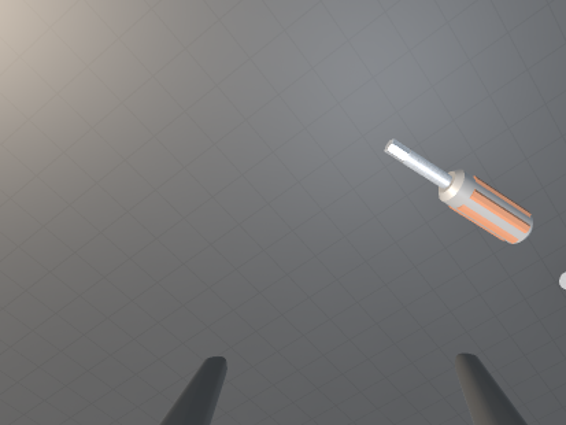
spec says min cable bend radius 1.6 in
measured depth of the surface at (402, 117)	7.3 in
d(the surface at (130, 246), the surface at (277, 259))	3.1 in
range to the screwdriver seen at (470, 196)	7.1 in
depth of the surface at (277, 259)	9 in
